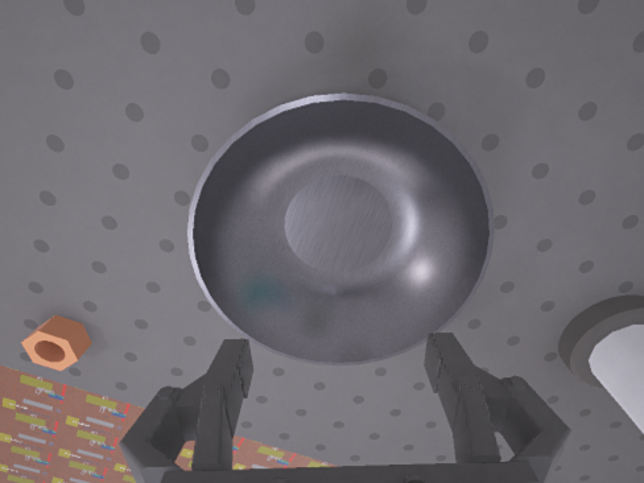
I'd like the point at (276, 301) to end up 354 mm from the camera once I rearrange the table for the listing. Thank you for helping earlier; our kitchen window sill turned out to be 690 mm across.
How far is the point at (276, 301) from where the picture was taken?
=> 264 mm
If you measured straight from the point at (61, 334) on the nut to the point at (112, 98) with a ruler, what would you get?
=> 197 mm
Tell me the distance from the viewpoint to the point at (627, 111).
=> 217 mm
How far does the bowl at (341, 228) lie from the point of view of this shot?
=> 253 mm
